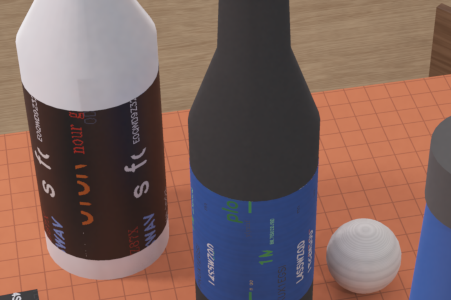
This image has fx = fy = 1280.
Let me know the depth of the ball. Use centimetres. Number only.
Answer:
66.1
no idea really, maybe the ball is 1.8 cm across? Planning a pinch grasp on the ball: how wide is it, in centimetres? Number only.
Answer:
3.9
